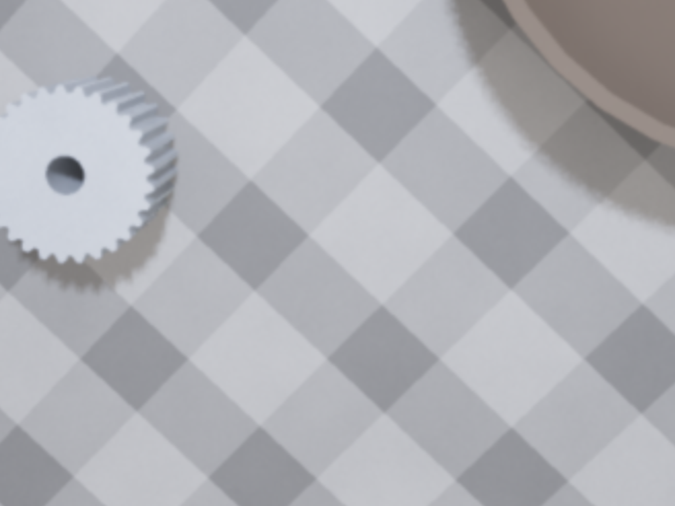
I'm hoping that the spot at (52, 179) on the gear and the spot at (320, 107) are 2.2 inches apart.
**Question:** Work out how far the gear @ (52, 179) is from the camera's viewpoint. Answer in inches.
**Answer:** 9.3 inches

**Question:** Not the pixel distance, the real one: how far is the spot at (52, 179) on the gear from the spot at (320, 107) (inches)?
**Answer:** 2.1 inches

